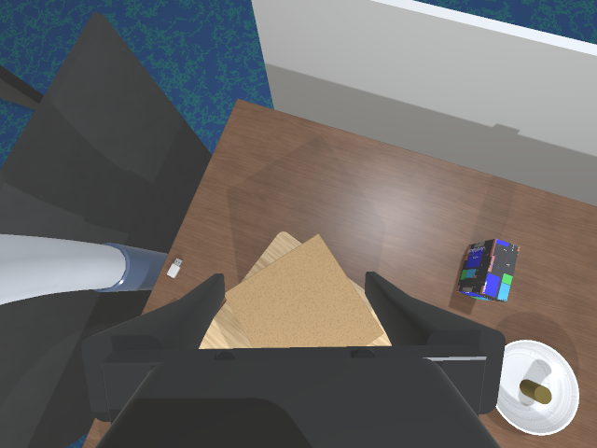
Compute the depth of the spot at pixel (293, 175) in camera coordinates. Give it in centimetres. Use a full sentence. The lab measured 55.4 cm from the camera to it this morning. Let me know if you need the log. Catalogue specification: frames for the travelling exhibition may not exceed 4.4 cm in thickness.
In camera coordinates, the spot at pixel (293, 175) has a depth of 55.4 cm.
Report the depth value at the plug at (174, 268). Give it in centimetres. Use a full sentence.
Relative to the camera, the plug at (174, 268) sits at a depth of 51.9 cm.
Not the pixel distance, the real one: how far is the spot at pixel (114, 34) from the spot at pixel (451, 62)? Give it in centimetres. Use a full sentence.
The 3D distance between the spot at pixel (114, 34) and the spot at pixel (451, 62) comes to 64 cm.
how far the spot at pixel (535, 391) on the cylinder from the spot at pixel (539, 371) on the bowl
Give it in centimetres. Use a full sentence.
From the spot at pixel (535, 391) on the cylinder to the spot at pixel (539, 371) on the bowl it is 4.9 cm.
